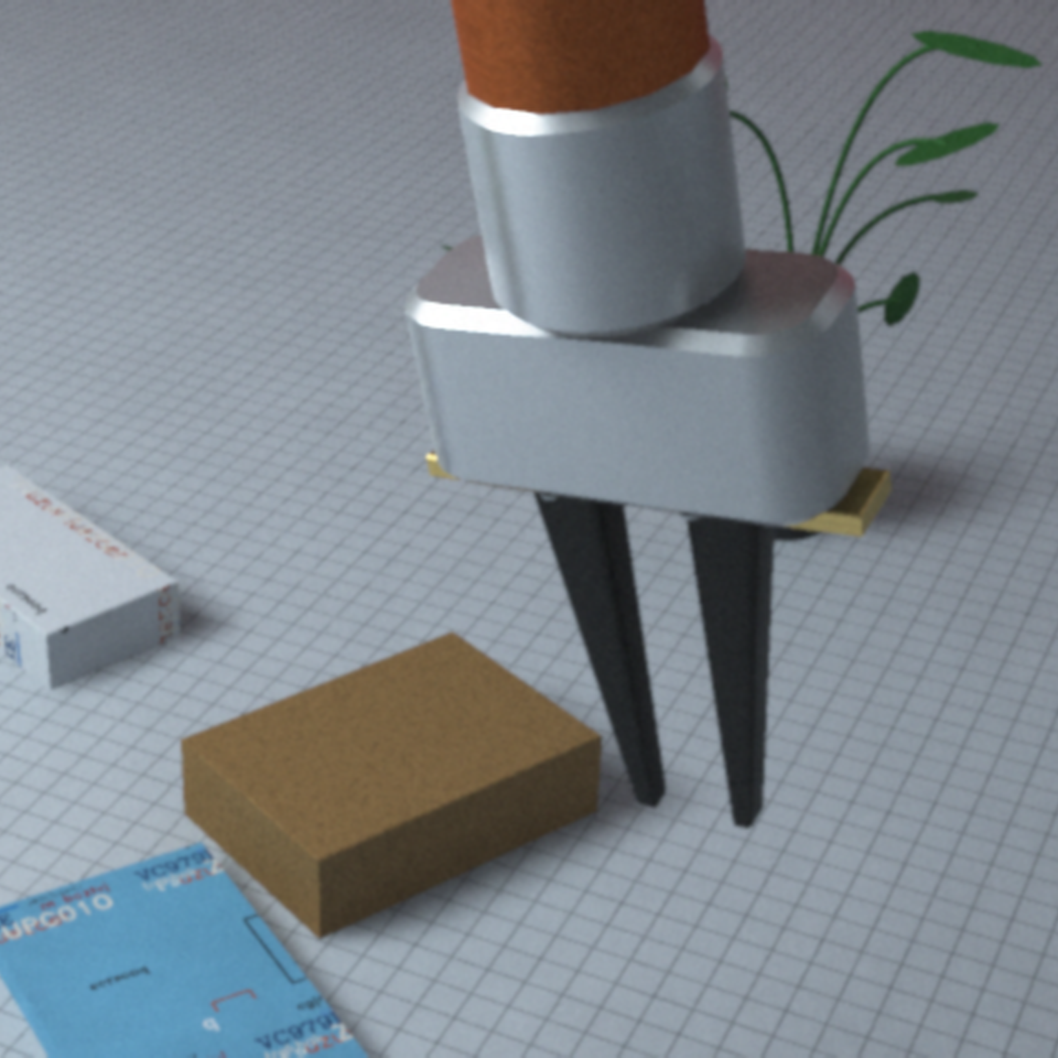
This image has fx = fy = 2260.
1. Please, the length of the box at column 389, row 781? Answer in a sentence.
The span of the box at column 389, row 781 along its longest direction is 183 mm.
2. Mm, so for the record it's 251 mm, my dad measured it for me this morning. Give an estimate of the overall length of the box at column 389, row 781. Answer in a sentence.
The longest visible dimension of the box at column 389, row 781 is 251 mm.
